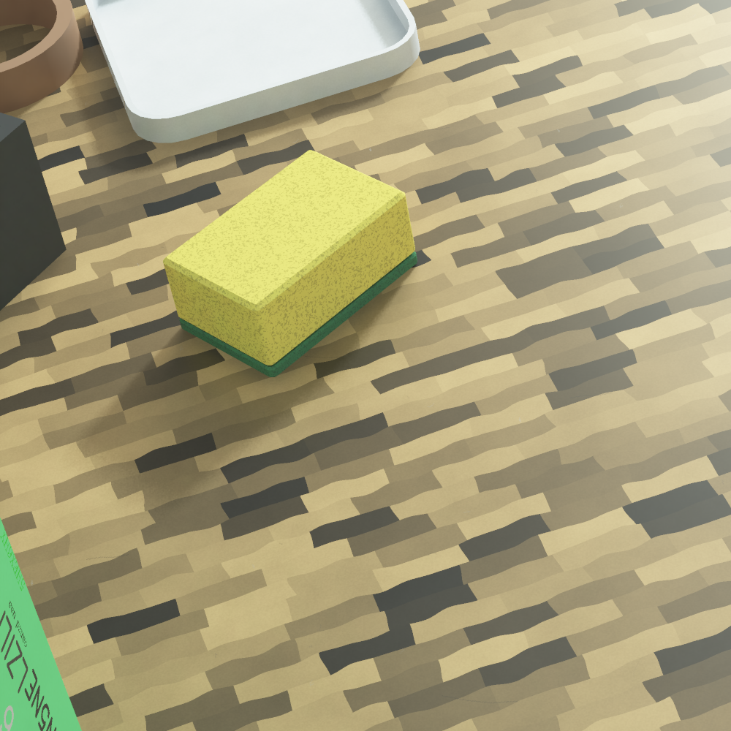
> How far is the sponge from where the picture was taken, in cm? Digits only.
95
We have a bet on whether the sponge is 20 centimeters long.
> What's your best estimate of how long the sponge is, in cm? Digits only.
11
